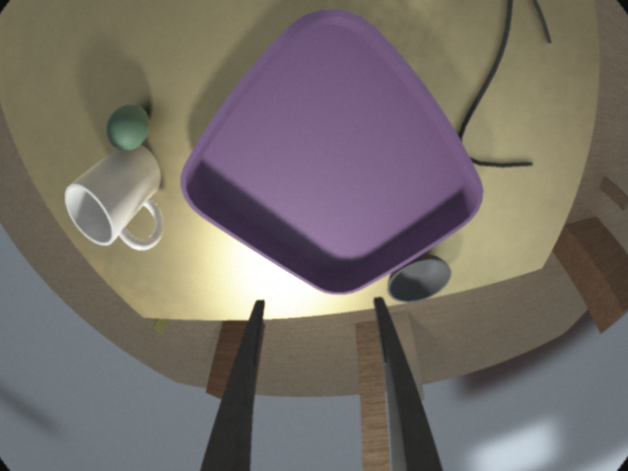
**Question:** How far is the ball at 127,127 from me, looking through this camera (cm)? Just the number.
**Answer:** 14

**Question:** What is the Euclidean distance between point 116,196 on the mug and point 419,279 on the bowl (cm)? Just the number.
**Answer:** 35.2

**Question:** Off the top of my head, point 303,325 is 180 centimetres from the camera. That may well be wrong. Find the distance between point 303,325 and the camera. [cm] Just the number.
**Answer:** 177.6

